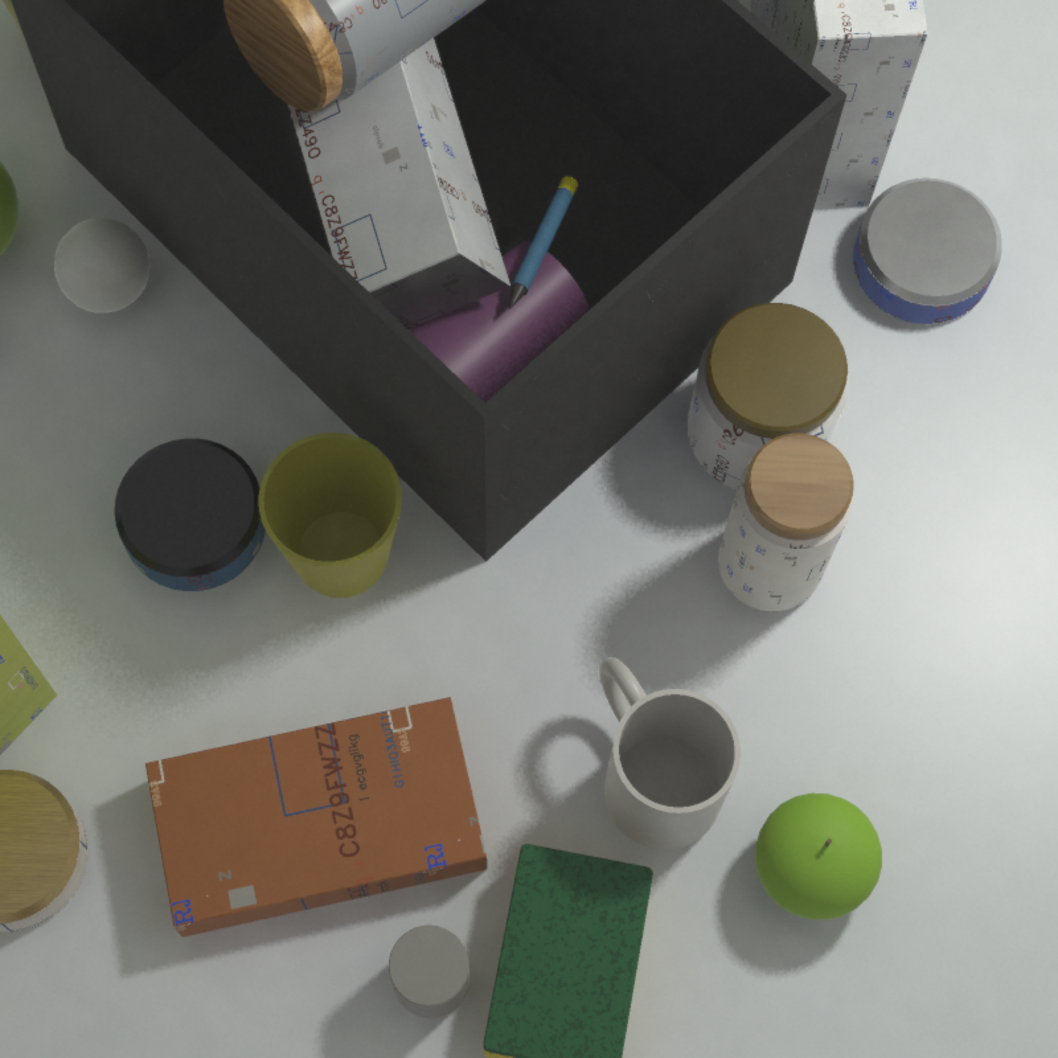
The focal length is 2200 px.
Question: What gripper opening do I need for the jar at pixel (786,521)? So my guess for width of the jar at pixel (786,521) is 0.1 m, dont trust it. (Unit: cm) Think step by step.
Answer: Distance ~ 116.6 cm
Edge pixels: (733, 504), (837, 539)
Span in pixels = sqrt((837 - 733)**2 + (539 - 504)**2) = 110 px
Actual span = distance * span in pixels / focal length = 116.6 * 110 / 2200 = 5.8 cm
